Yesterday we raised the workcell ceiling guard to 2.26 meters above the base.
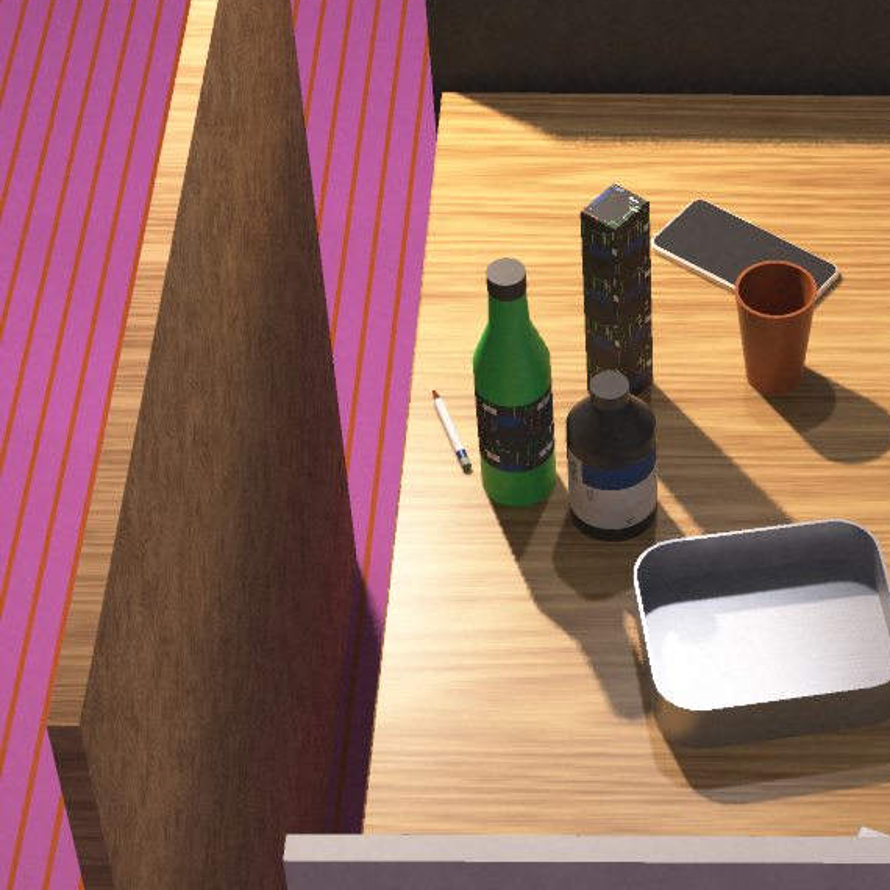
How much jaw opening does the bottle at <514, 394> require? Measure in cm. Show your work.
Distance from the camera ≈ 248.3 cm
Opposite edges: (475, 383), (550, 379)
Span in pixels = √((550 − 475)² + (383 − 379)²) = 75 px
Focal length ≈ 3230 px
True span = distance from the camera × span in pixels ÷ focal length = 248.3 × 75 ÷ 3230 = 5.8 cm
